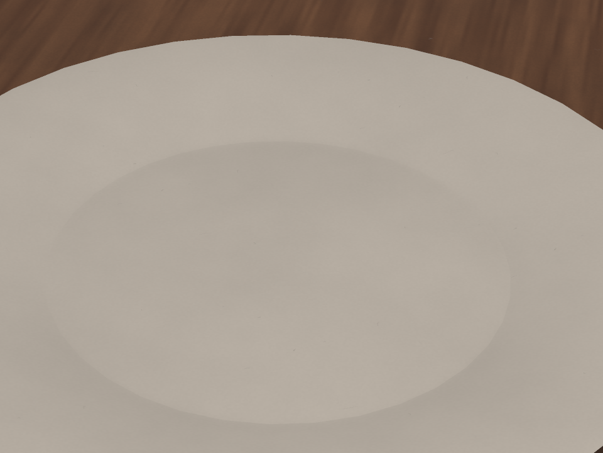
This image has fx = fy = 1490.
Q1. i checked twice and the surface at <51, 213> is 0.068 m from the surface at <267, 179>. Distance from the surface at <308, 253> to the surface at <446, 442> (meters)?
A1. Straight line: 0.092 m.

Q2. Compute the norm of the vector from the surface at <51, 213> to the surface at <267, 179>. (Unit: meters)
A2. Straight line: 0.068 m.

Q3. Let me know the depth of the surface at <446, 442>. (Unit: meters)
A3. The camera is 0.359 m from the surface at <446, 442>.

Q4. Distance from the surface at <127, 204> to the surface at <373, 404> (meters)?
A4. Straight line: 0.113 m.

